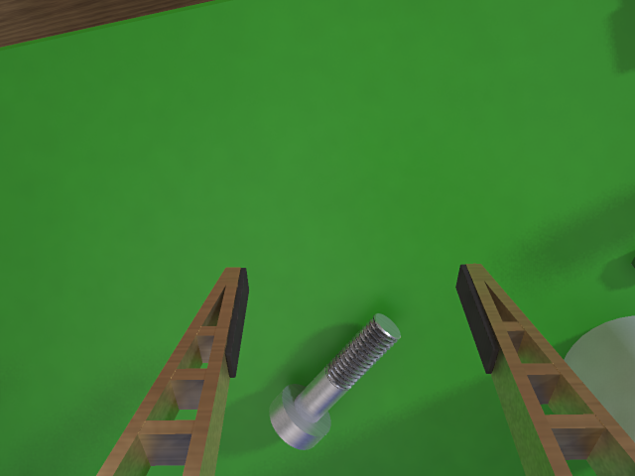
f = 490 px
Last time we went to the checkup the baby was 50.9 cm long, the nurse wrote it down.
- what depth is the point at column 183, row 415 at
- 28 cm from the camera.
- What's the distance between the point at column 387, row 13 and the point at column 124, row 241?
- Looks like 17 cm.
